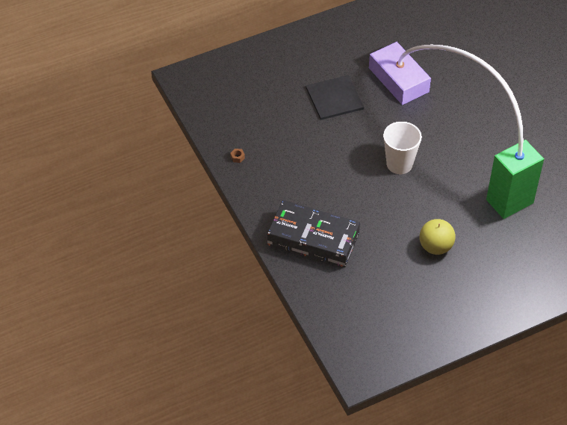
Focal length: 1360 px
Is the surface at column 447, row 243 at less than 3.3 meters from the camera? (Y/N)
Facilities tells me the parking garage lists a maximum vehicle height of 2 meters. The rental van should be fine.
Y.
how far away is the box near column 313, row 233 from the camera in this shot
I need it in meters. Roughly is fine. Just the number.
2.6
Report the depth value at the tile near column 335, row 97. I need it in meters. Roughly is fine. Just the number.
2.9
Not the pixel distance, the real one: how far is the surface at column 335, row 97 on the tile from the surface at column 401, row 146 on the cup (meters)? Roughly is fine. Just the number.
0.2
